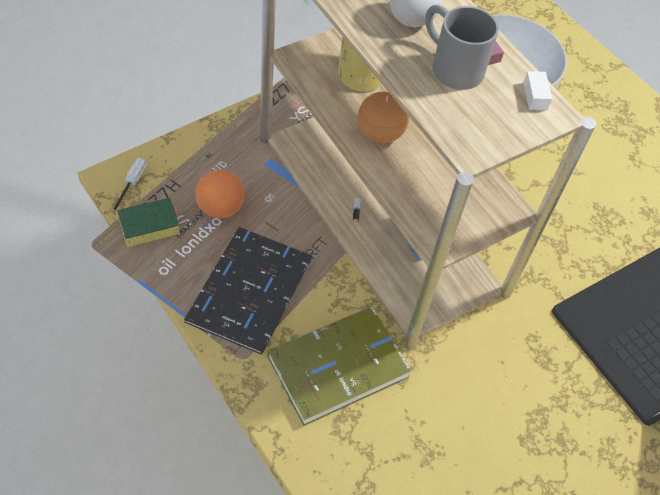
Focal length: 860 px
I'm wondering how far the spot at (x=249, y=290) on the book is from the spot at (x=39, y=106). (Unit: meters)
1.279
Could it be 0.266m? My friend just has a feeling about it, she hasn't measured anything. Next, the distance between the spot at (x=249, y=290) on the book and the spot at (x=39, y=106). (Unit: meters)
1.279
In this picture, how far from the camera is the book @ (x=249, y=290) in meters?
1.352
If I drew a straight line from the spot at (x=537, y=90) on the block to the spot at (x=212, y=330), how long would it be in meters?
0.596
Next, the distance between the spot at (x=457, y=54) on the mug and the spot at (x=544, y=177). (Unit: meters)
0.576
